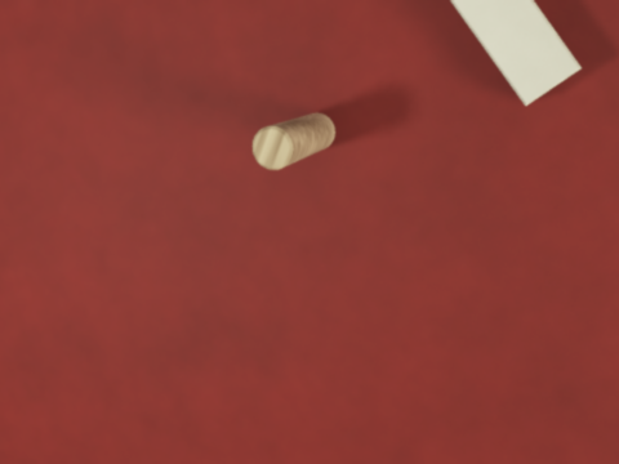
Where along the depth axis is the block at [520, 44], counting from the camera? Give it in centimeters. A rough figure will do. I'd estimate 31 cm.
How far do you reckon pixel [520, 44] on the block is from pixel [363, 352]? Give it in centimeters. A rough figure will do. About 20 cm, straight-line.
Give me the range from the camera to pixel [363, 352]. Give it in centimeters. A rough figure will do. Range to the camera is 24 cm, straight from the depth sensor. The depth is 24 cm.
